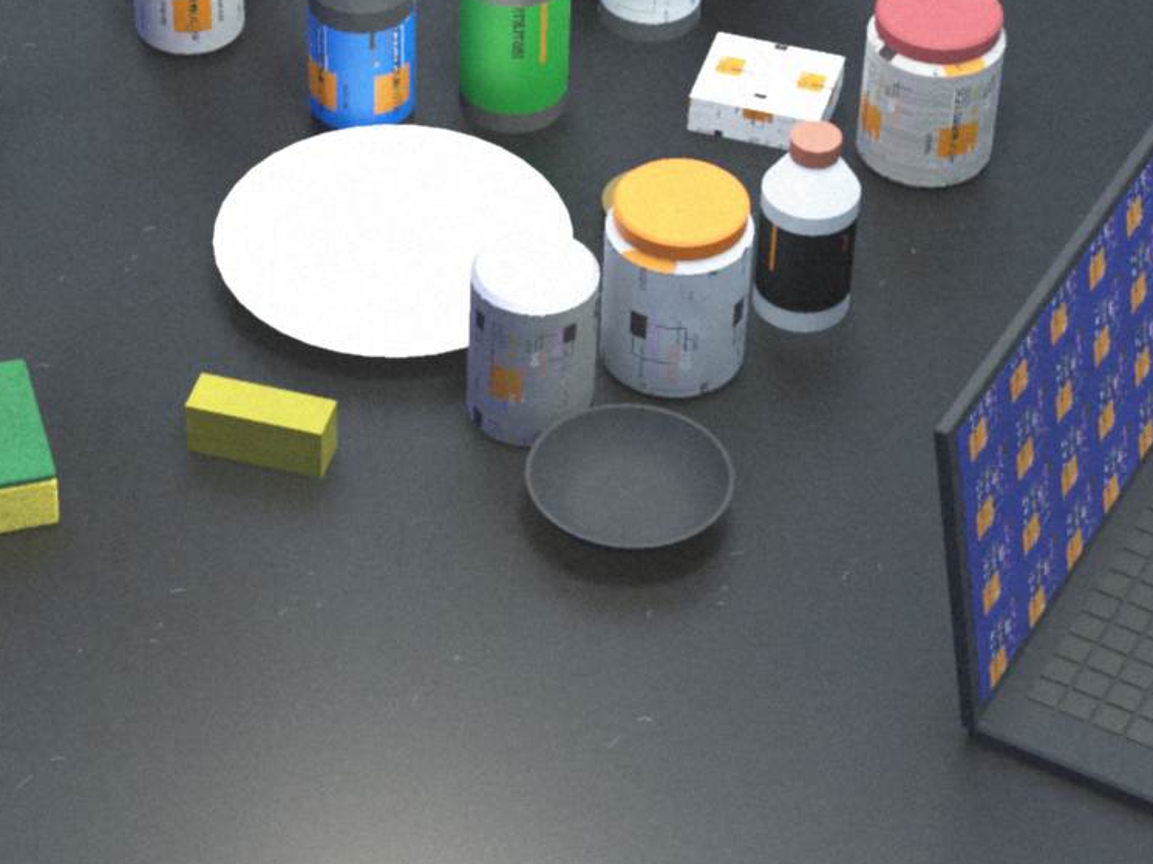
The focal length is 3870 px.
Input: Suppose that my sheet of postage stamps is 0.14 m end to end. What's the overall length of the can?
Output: That's around 0.13 m.
